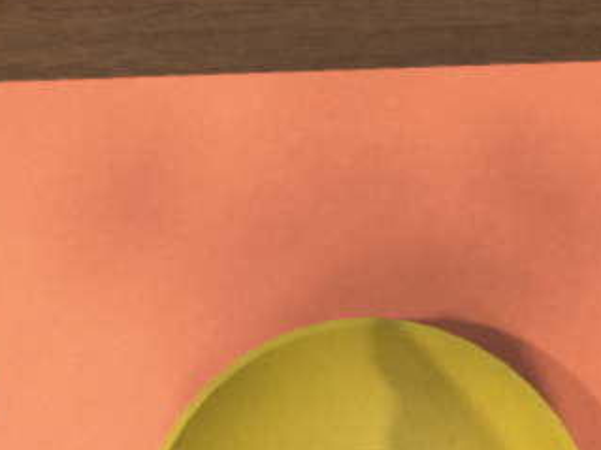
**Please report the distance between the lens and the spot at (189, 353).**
31 cm from the camera.

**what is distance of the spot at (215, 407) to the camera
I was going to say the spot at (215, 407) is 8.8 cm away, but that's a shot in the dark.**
Depth: 26.1 cm.

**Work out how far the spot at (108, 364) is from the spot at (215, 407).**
The distance is about 6.7 cm.

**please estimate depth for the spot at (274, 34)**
It's 164.7 cm away.

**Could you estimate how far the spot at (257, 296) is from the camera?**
It's roughly 31.9 cm from the lens.

